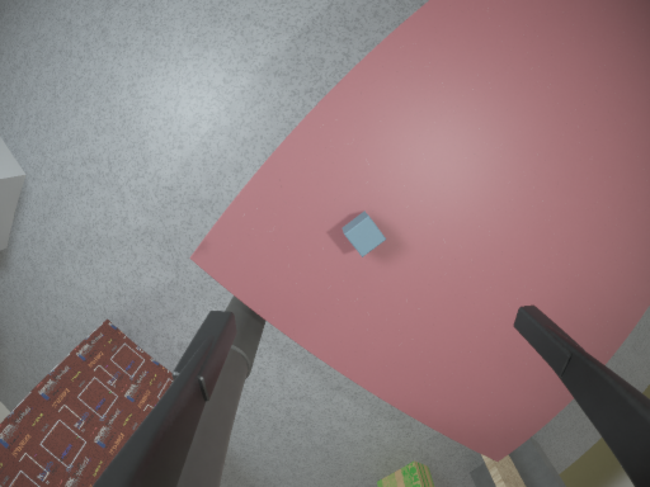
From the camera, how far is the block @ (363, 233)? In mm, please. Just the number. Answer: 380
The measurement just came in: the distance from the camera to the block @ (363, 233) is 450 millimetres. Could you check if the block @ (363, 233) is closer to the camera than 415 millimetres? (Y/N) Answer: N
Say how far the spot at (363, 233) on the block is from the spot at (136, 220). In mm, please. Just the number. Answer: 1534
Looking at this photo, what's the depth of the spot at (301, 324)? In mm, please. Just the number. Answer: 543
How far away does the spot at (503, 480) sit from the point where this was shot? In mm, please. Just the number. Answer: 1342
